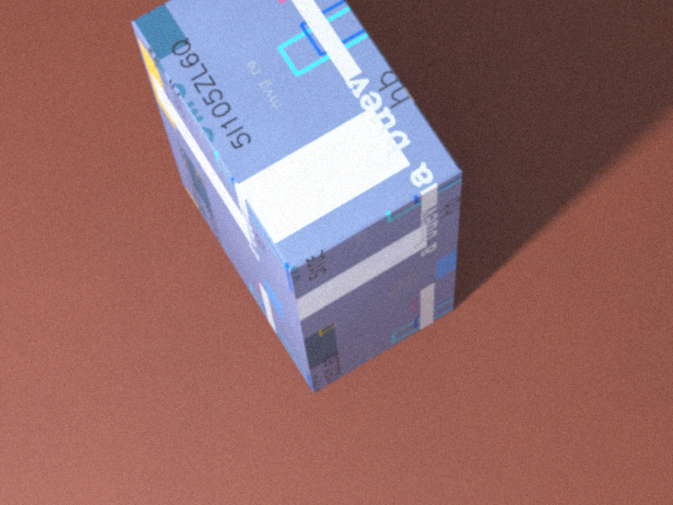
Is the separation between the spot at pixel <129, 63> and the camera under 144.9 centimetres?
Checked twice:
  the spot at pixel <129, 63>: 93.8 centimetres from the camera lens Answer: yes
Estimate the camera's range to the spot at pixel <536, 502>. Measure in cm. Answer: 85.9
